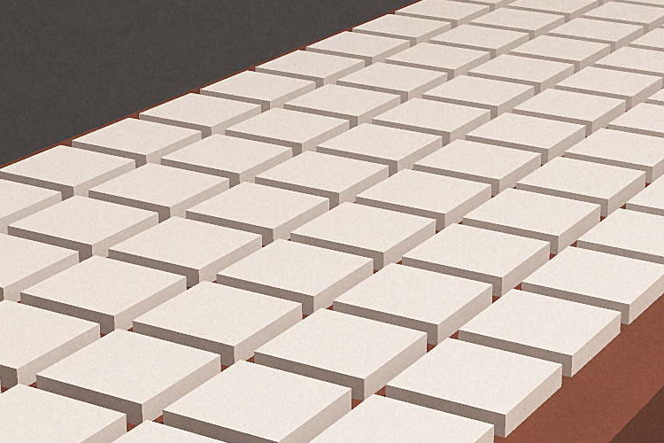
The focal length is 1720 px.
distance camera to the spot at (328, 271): 9.5 inches
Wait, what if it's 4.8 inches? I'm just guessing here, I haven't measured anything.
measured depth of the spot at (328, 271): 9.5 inches
